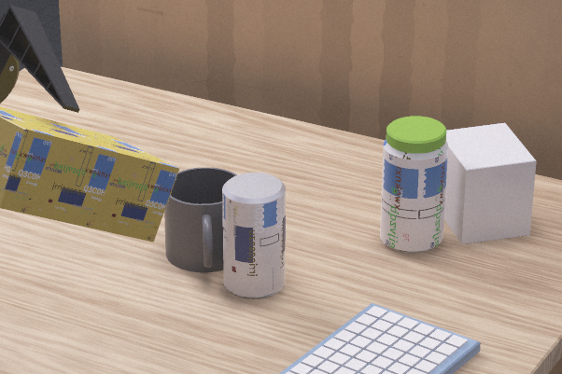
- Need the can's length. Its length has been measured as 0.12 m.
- 0.12 m.
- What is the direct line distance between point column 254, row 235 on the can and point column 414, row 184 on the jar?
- Around 0.17 m.
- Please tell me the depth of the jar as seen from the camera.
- Around 1.85 m.
